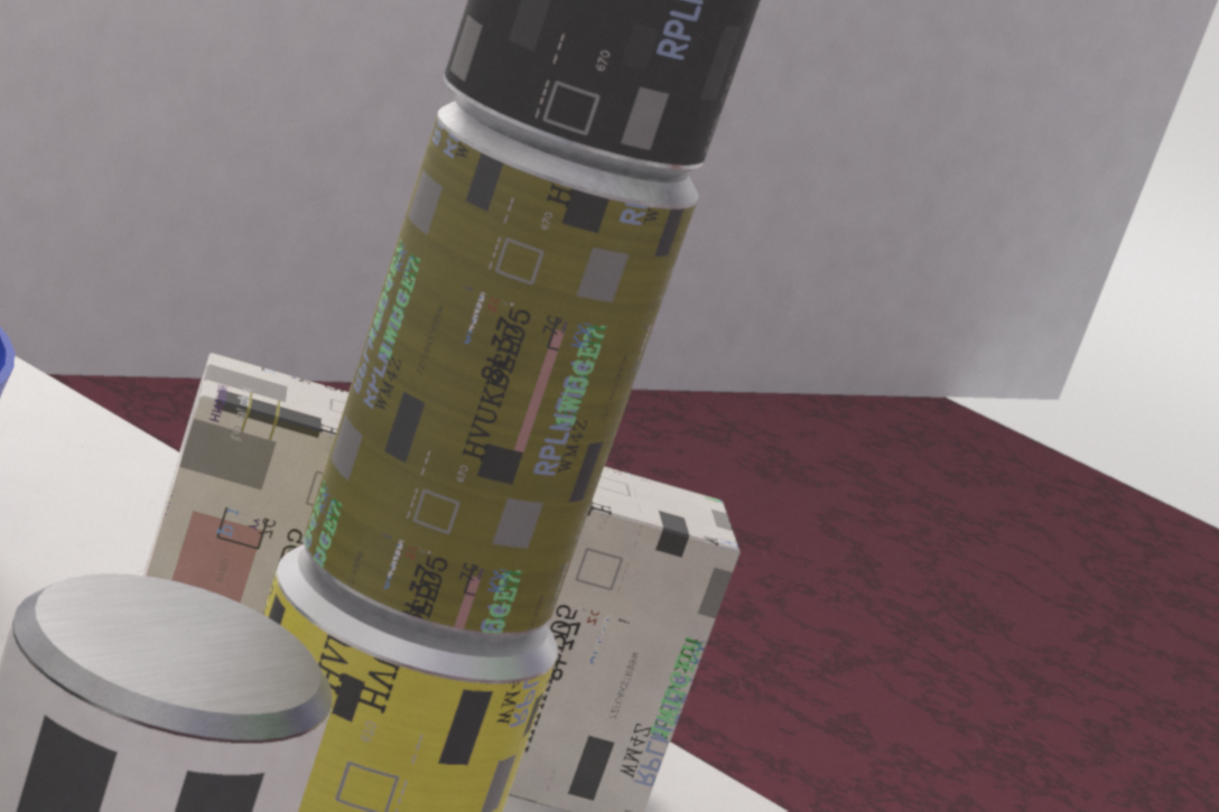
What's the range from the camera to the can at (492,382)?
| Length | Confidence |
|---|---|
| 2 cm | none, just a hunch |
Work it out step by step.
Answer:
Real size ~ 12.0 cm
Edge pixels: (416, 629), (566, 159)
Size in the image = sqrt((566 - 416)**2 + (629 - 159)**2) = 493 px
Focal length ~ 2640 px
Depth = focal length * real size / size in the image = 2640 * 12.0 / 493 = 64.3 cm
